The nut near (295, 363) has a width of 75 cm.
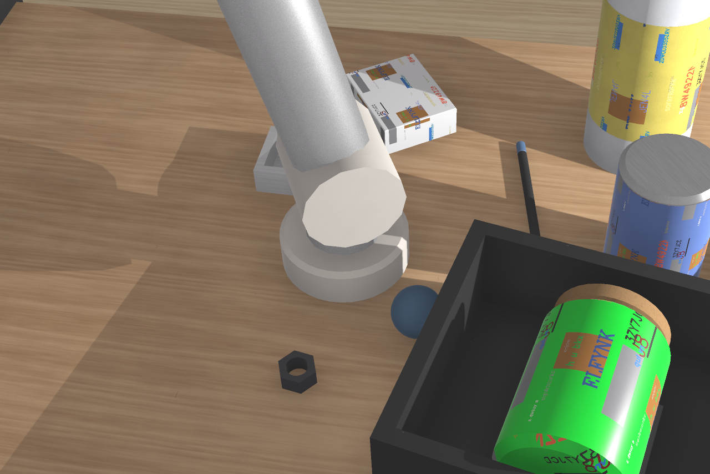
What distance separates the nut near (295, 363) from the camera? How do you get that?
75 cm can't be right, so I'll go by the picture.
Physical size ~ 2.5 cm
Edge pixels: (280, 374), (315, 369)
Size in the image = sqrt((315 - 280)**2 + (374 - 369)**2) = 35 px
Focal length ~ 1090 px
Depth = focal length * physical size / size in the image = 1090 * 2.5 / 35 = 77.9 cm
